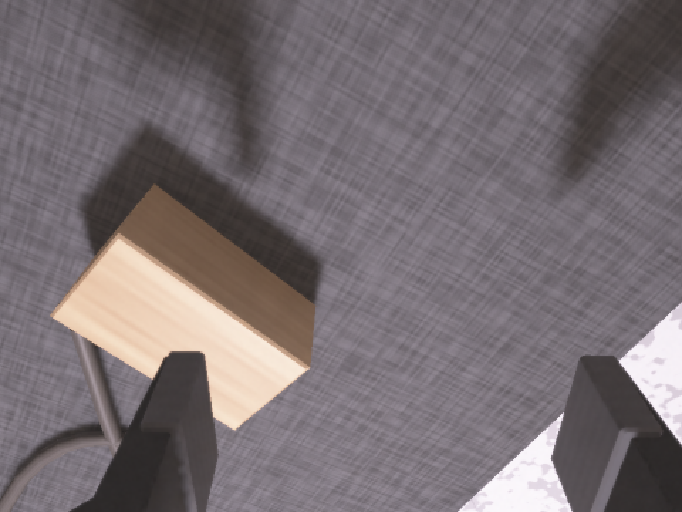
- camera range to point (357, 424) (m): 0.186
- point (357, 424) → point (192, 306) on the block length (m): 0.082
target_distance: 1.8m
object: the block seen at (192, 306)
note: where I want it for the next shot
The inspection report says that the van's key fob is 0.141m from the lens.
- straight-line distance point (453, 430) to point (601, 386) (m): 0.102
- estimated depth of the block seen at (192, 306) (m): 0.129
